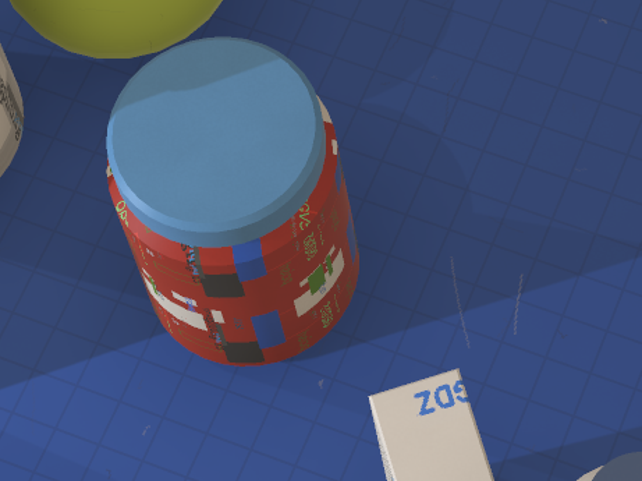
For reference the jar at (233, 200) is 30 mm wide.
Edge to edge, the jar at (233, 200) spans 30 mm.
